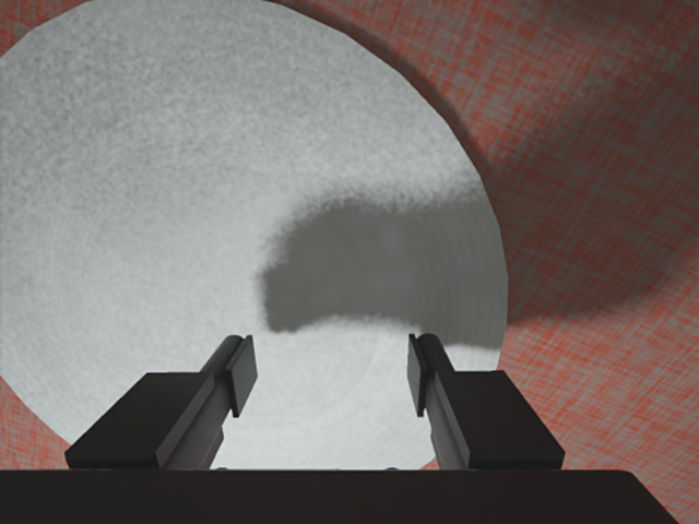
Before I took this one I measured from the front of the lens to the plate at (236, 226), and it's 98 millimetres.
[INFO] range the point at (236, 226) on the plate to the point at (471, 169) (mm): 75
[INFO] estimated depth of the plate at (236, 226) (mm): 98
